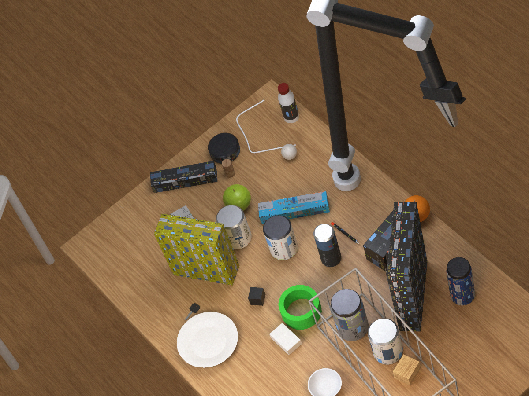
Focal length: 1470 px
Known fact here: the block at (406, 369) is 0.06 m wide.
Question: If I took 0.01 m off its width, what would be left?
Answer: 0.05 m.

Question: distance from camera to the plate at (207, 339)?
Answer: 4.25 m.

